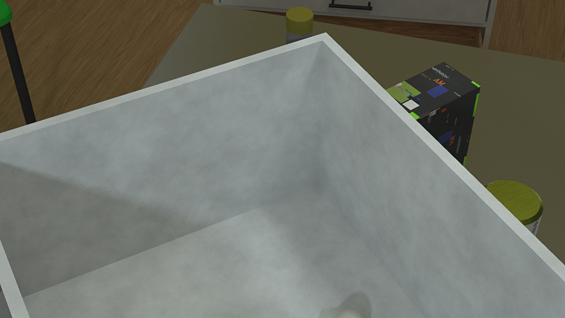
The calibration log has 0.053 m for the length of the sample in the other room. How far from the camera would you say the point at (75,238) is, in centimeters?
88.9 cm.
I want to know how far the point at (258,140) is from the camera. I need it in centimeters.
93.4 cm.
